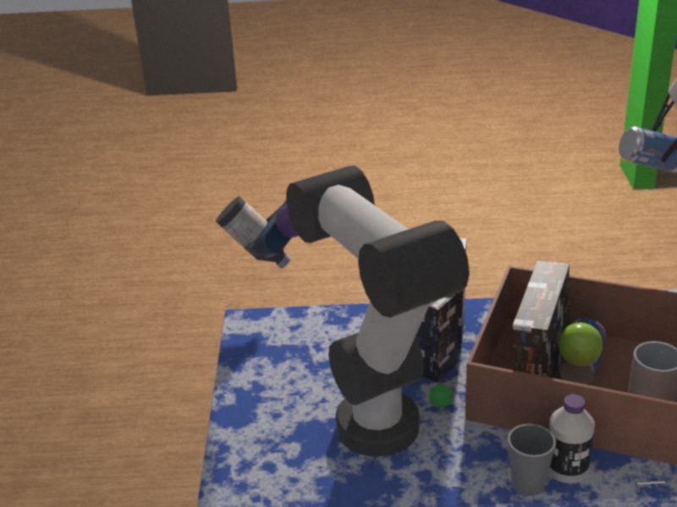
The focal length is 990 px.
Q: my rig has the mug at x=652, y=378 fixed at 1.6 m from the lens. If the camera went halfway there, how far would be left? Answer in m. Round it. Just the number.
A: 0.8
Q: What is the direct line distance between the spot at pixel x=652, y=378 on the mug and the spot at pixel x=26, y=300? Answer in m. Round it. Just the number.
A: 2.4
